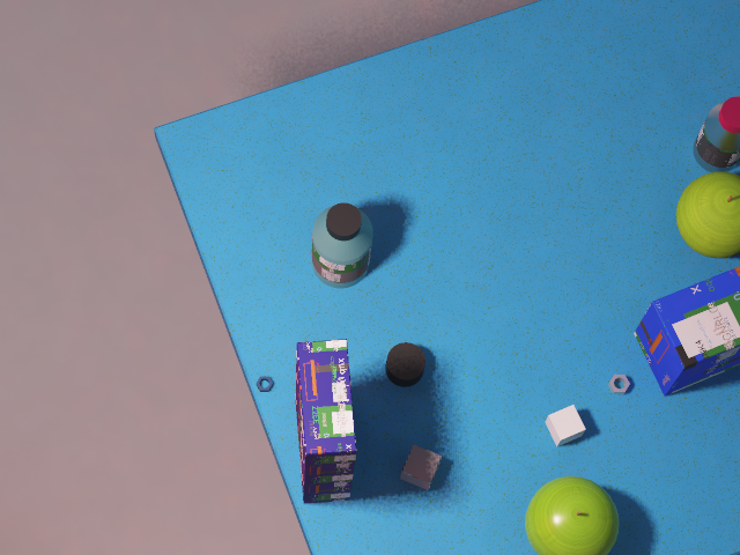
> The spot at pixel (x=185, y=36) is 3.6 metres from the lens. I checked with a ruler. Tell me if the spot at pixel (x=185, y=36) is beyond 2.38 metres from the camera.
Yep
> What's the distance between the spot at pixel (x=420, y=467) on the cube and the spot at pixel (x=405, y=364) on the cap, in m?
Straight line: 0.12 metres.
